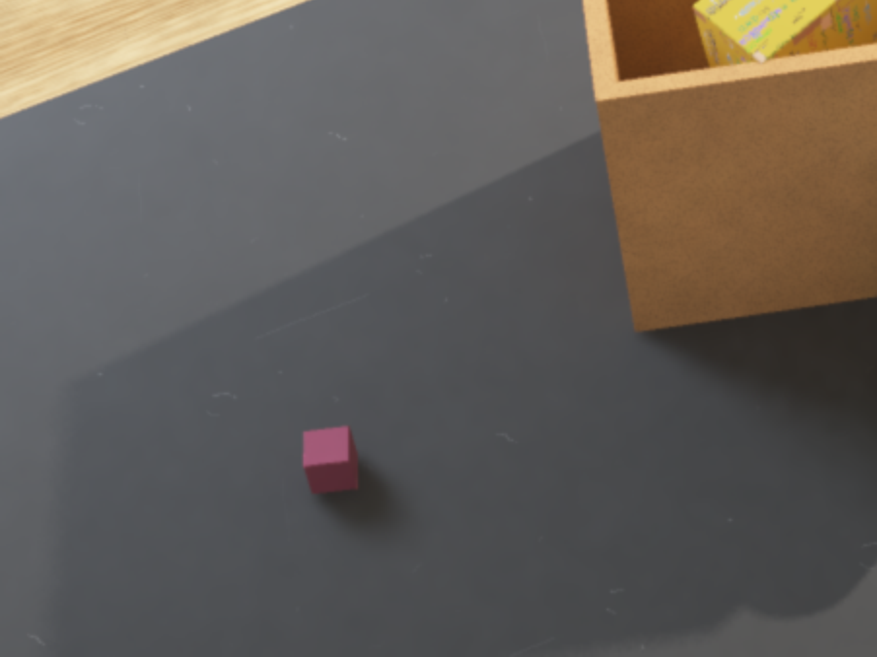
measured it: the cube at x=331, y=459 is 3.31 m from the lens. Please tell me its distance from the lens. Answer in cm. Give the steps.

Depth = 331.0 cm (your figure)
So the depth is 331.0 cm.
